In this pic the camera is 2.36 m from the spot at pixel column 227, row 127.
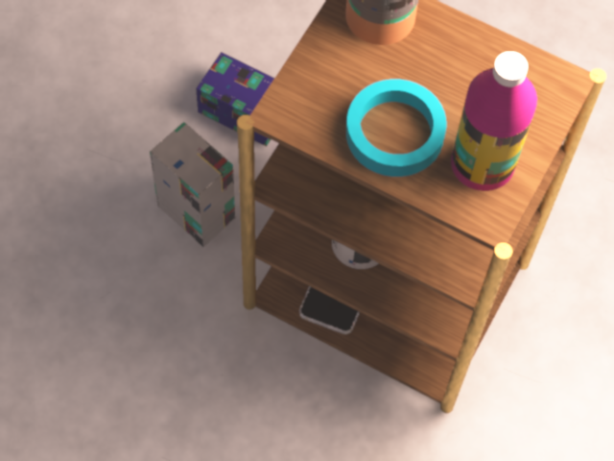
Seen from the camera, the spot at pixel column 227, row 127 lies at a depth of 2.36 m.
